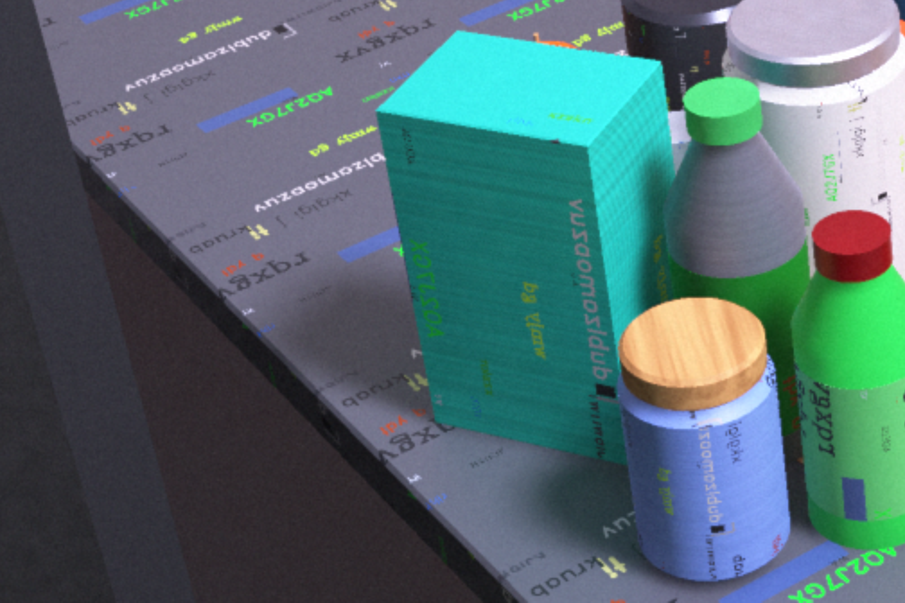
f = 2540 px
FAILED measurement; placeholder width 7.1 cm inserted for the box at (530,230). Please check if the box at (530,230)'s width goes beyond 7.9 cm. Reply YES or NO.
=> YES
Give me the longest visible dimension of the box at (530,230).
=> 17.3 cm
